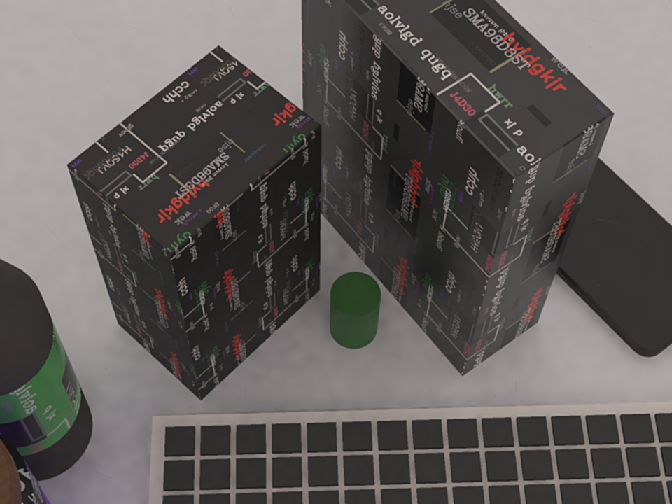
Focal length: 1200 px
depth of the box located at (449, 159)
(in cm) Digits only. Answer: 54.5
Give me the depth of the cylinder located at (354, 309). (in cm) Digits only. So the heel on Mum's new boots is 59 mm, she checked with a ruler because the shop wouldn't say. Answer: 65.5
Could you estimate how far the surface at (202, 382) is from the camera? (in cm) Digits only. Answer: 65.5
